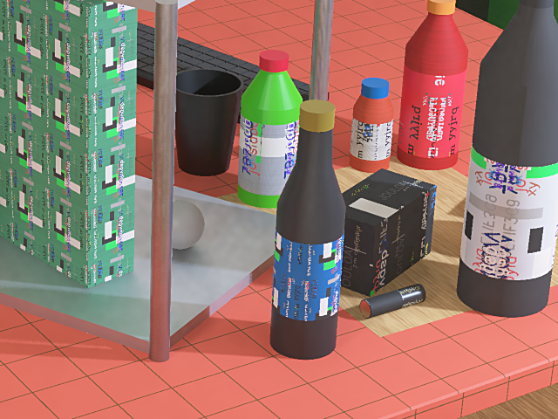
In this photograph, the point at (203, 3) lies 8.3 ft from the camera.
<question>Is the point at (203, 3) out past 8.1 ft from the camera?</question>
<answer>yes</answer>
